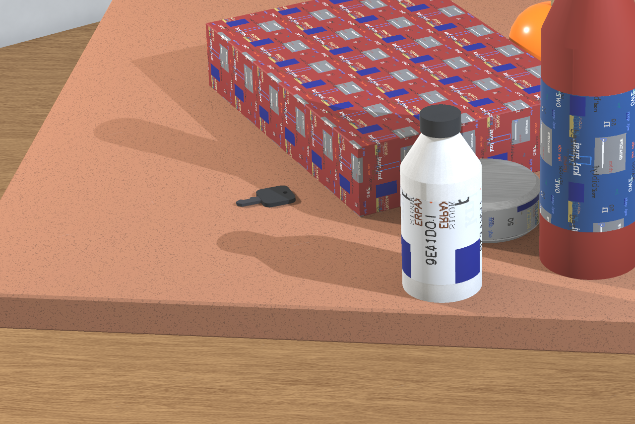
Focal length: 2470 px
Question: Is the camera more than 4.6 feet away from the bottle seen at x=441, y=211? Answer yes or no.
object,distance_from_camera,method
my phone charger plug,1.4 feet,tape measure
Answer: Yes

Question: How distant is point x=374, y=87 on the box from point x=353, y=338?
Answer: 0.9 feet

